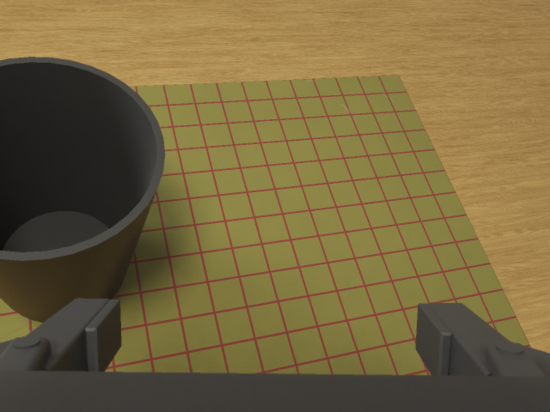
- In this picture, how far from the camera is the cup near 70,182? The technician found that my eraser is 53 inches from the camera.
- about 10.8 inches
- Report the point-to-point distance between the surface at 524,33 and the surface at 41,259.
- about 73.8 inches
